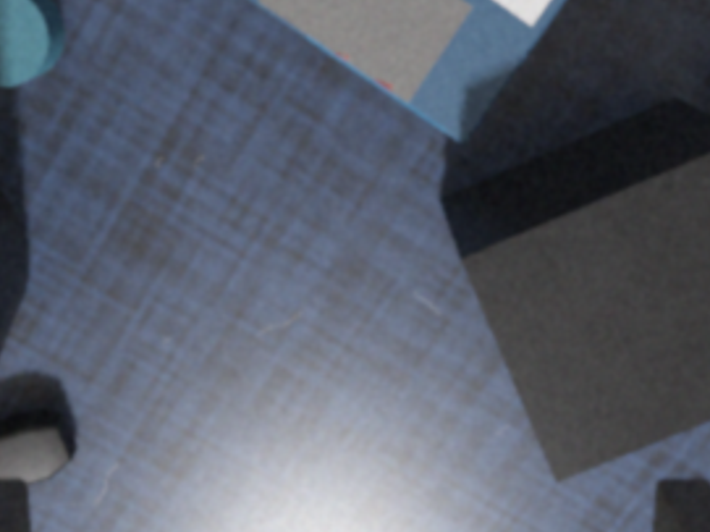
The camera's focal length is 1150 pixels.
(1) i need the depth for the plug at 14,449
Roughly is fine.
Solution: Depth: 0.29 meters.
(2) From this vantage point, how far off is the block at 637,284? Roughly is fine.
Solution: Somewhere near 0.24 meters.
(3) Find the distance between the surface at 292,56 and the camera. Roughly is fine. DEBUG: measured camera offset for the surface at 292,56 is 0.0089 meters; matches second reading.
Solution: 0.0089 meters can't be right. It looks like about 0.28 meters.
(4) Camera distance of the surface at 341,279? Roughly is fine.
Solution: That's 0.3 meters.
